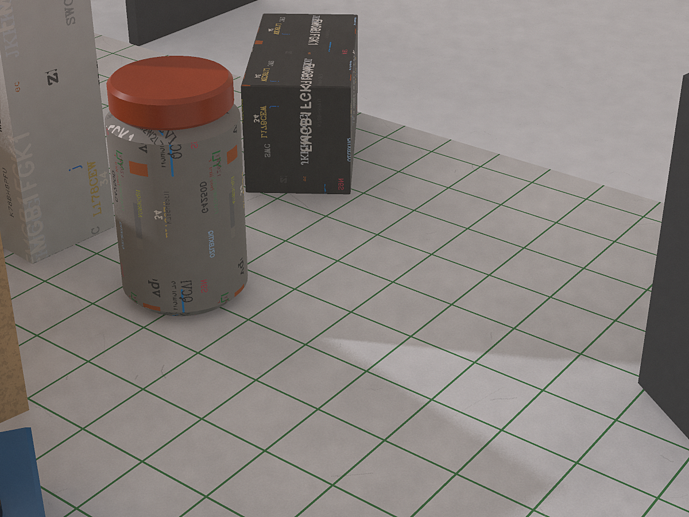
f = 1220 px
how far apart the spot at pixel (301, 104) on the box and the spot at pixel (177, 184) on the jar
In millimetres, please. Approximately 148 mm.
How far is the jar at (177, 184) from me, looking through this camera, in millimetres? Maybe 556 mm.
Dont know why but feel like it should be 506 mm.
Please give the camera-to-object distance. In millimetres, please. It's roughly 556 mm from the lens.
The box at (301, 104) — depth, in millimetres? The camera is 684 mm from the box at (301, 104).
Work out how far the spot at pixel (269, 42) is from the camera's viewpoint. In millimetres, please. Roughly 739 mm from the viewpoint.
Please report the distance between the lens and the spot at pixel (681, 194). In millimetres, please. Approximately 488 mm.
